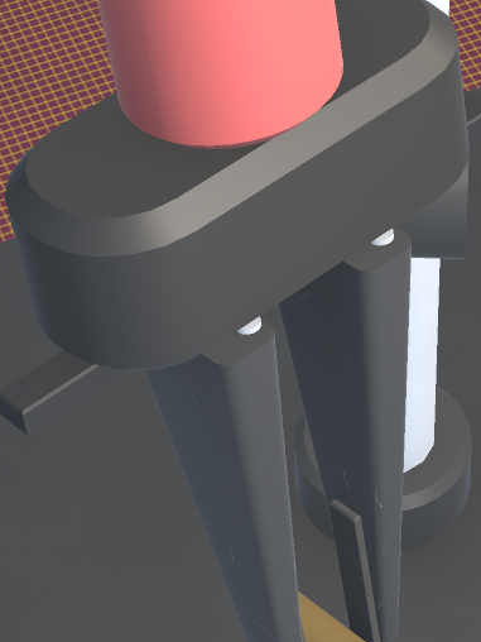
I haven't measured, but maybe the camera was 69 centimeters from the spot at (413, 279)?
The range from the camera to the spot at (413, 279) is 89.2 centimeters.
